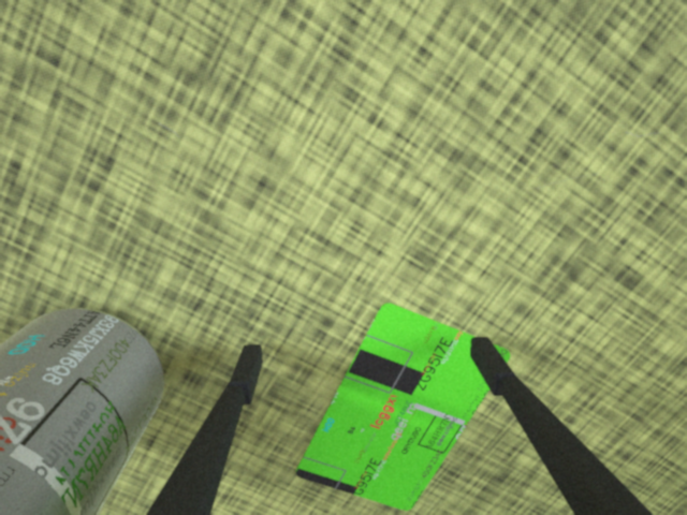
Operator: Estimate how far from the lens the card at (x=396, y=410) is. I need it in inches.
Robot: approx. 6.8in
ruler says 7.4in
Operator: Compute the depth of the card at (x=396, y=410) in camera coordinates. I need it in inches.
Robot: 7.4in
